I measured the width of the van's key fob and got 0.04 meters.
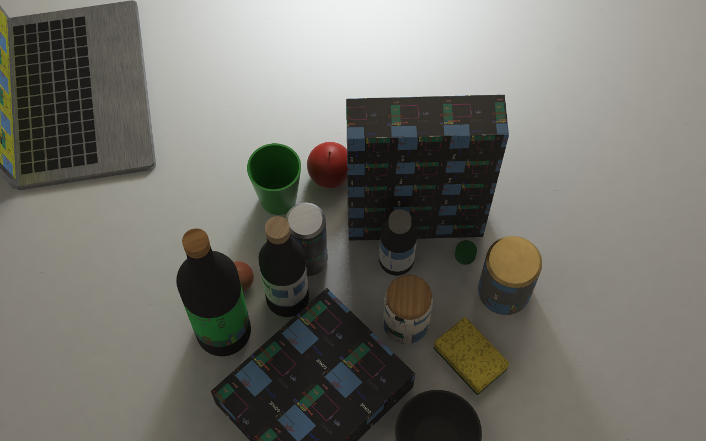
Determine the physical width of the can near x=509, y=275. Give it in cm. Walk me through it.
Distance ≈ 145.5 cm
Endpoints: (483, 266), (535, 284)
Span in pixels = √((535 - 483)² + (284 - 266)²) = 55 px
Focal length ≈ 1120 px
Actual span = distance · span in pixels / focal length = 145.5 · 55 / 1120 = 7.1 cm
